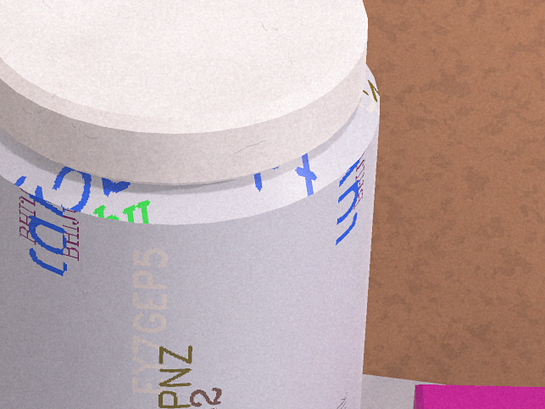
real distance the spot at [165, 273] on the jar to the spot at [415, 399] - 8.9 centimetres.
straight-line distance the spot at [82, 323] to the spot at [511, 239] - 14.9 centimetres.
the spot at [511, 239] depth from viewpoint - 69.2 centimetres.
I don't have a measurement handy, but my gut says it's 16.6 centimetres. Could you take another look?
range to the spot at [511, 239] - 69.2 centimetres.
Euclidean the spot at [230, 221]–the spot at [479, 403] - 9.4 centimetres.
